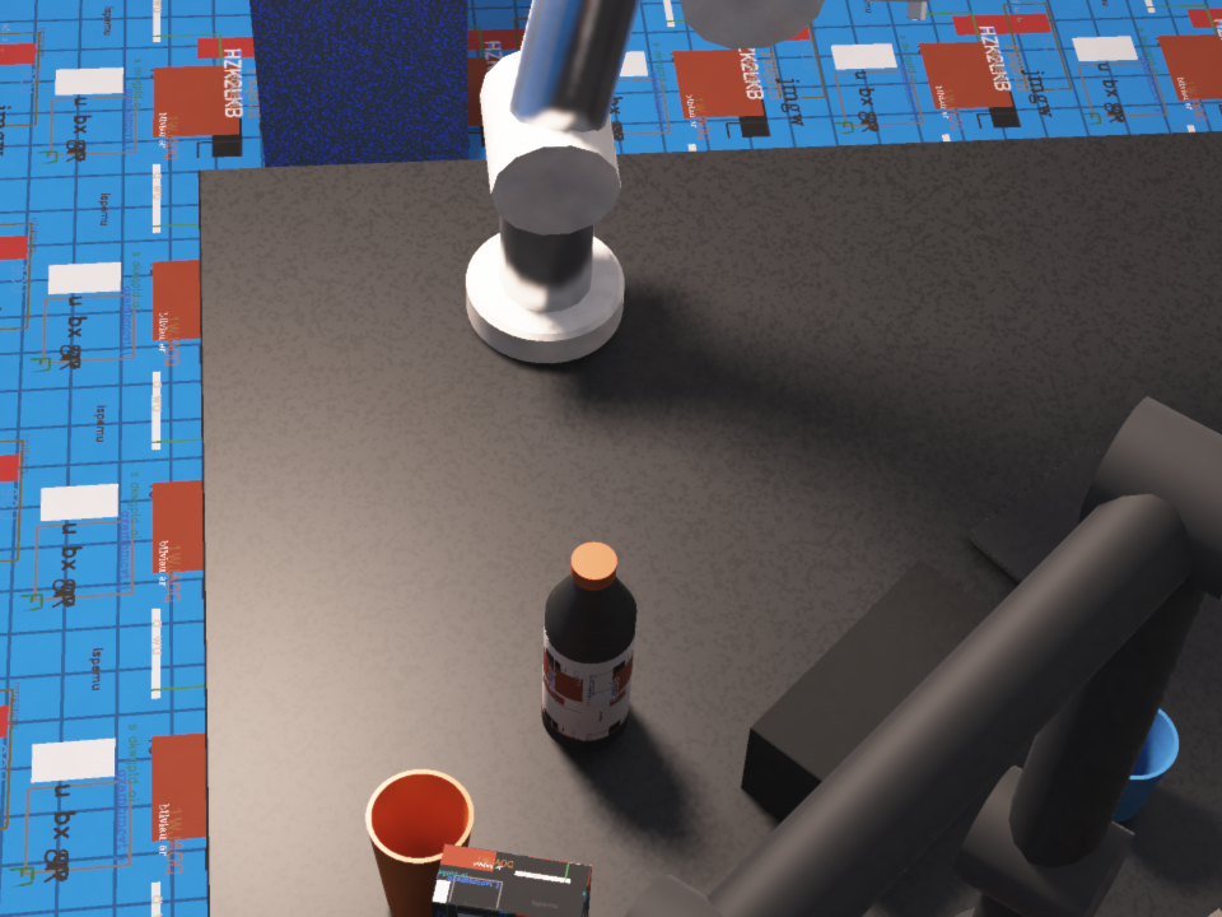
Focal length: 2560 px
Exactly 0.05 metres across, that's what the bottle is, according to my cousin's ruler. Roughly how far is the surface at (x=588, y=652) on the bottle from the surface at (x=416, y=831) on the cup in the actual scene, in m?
0.14 metres
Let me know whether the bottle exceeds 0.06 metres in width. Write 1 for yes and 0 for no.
0
